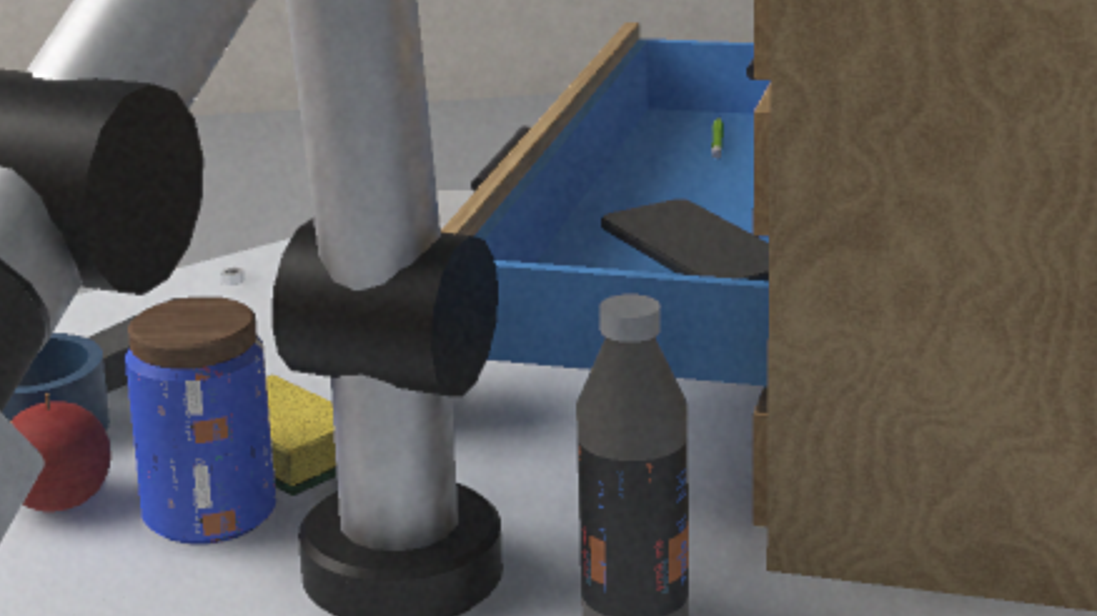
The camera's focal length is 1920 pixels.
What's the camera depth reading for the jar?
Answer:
Approximately 107.6 centimeters.
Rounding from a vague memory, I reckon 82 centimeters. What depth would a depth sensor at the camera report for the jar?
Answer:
It's about 107.6 centimeters away.
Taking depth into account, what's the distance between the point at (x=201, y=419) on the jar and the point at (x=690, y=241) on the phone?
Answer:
Around 33.9 centimeters.
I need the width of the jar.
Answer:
Looks like 7.6 centimeters.
